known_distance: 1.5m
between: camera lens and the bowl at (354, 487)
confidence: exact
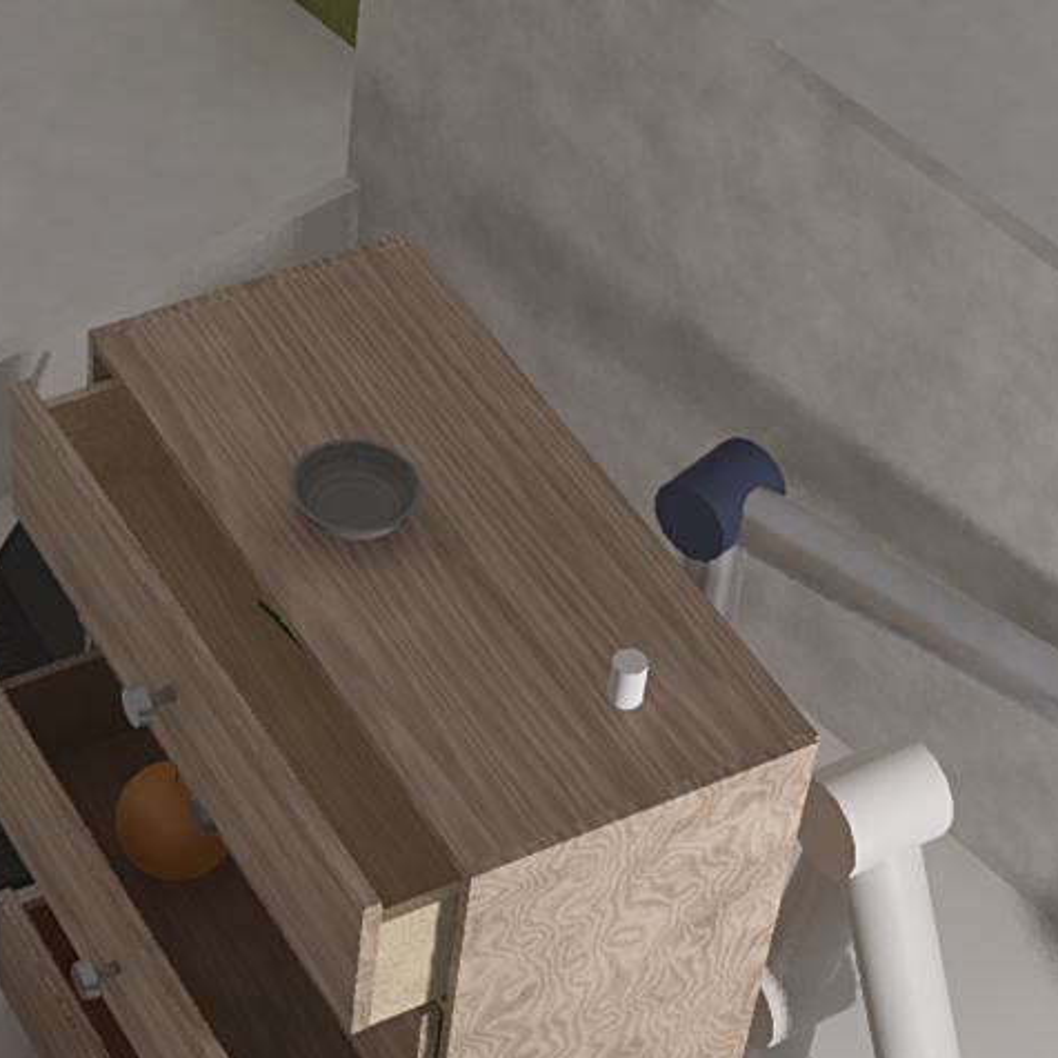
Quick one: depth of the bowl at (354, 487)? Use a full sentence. Measured from the camera, the bowl at (354, 487) is 1.5m away.
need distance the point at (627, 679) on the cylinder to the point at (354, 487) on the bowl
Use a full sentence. Taking depth into account, the point at (627, 679) on the cylinder and the point at (354, 487) on the bowl are 0.17m apart.
